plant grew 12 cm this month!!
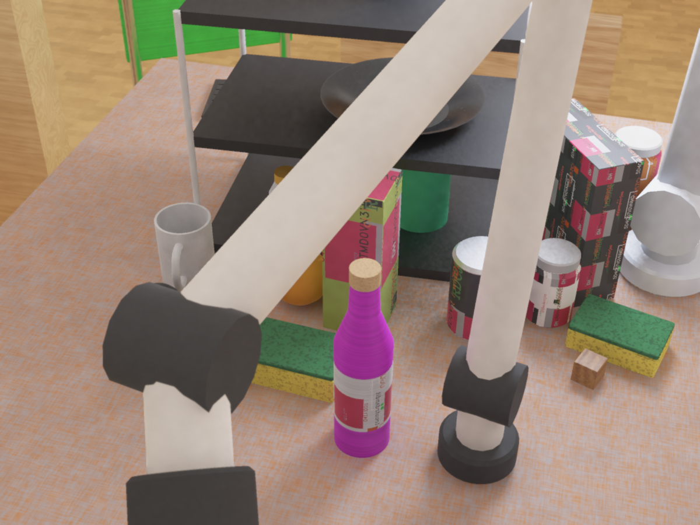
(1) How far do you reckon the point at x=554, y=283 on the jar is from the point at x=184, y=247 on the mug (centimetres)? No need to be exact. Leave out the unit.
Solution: 45
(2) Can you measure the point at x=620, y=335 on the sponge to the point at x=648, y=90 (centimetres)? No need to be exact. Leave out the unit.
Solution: 261
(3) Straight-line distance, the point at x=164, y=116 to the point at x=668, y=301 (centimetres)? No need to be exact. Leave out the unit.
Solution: 85
